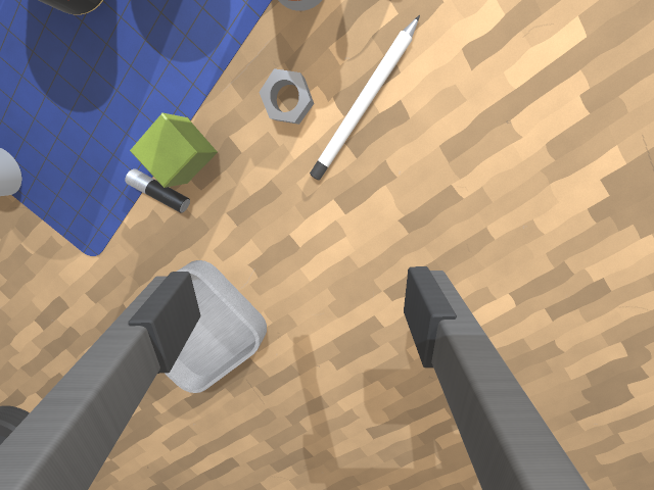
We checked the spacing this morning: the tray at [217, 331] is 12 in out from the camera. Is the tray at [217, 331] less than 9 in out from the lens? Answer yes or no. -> no
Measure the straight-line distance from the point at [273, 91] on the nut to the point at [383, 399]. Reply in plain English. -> Taking depth into account, the point at [273, 91] on the nut and the point at [383, 399] are 12 in apart.
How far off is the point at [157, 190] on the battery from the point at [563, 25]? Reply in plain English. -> The point at [157, 190] on the battery and the point at [563, 25] are 13 in apart.
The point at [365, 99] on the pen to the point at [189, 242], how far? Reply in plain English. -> In the real scene, the point at [365, 99] on the pen and the point at [189, 242] are separated by 8 in, point to point.
